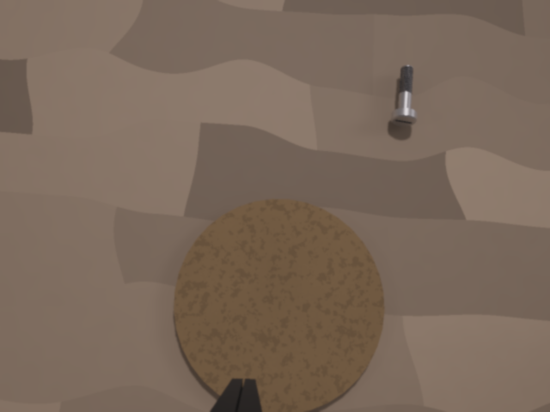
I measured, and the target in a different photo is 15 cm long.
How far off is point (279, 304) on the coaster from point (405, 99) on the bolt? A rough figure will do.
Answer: around 11 cm
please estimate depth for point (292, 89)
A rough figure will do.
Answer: around 22 cm
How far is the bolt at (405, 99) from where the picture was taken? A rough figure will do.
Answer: around 22 cm
